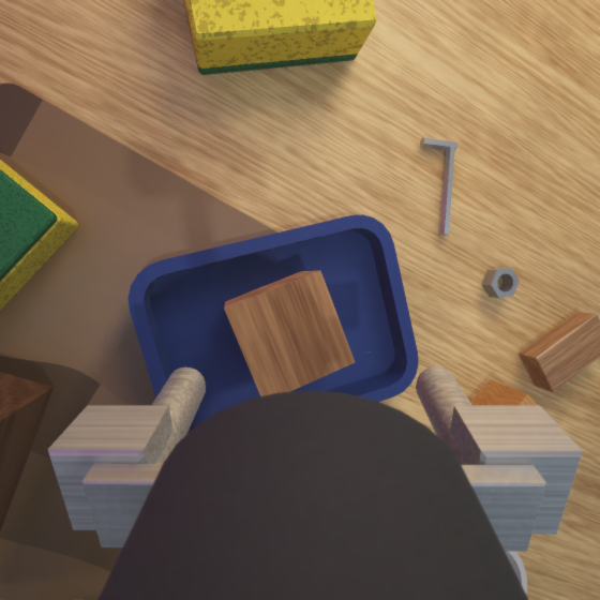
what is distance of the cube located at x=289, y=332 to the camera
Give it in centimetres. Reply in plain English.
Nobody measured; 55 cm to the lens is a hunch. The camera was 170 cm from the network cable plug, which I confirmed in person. The depth is 18.3 centimetres.
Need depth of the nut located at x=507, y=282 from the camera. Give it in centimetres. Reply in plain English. I'd estimate 26.1 centimetres.
